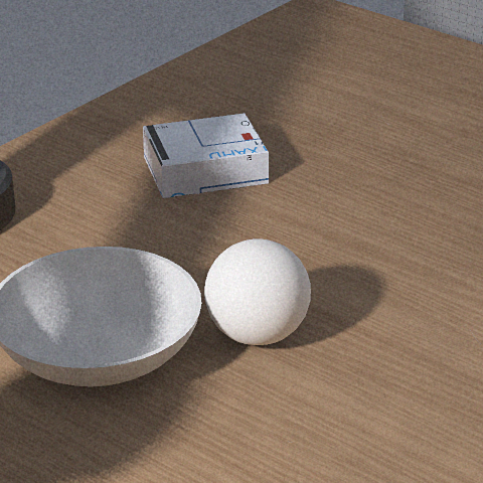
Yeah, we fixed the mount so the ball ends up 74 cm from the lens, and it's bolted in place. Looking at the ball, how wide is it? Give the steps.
Distance from the camera ≈ 74.0 cm (as stated)
Edge pixels: (205, 291), (310, 291)
Apparent span = 310 - 205 = 105 px
Focal length ≈ 1420 px
Real span = distance from the camera × apparent span / focal length = 74.0 × 105 / 1420 = 5.5 cm
